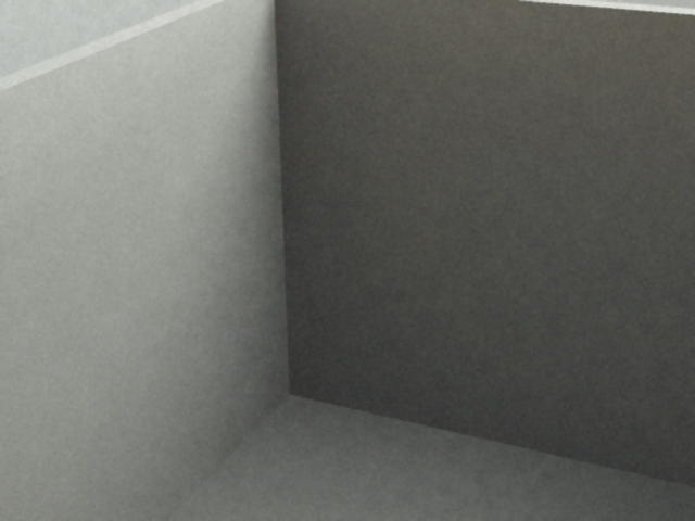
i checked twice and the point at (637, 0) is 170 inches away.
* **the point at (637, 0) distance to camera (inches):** 170
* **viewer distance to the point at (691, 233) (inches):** 19.8
